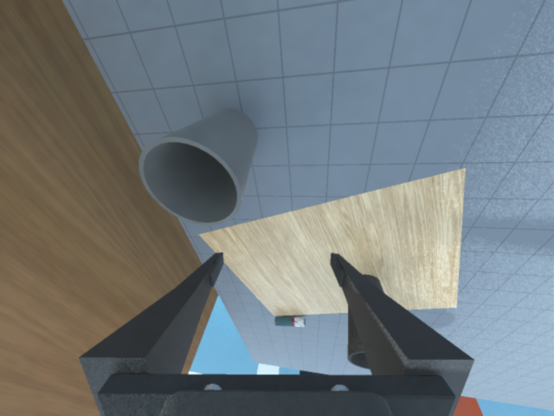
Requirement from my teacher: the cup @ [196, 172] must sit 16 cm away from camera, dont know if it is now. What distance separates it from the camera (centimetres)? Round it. About 19 cm
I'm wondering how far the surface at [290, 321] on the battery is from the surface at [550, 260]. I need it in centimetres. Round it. About 40 cm
